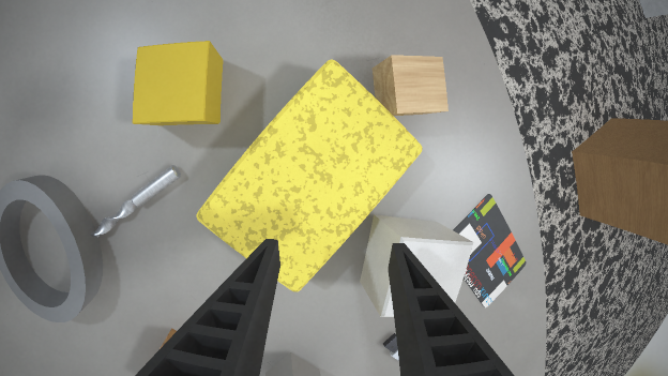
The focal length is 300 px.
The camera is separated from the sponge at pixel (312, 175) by 140 millimetres.
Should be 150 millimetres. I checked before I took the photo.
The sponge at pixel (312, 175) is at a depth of 150 millimetres.
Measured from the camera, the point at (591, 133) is 1185 millimetres away.
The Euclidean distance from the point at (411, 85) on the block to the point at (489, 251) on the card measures 153 millimetres.
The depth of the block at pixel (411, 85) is 150 millimetres.
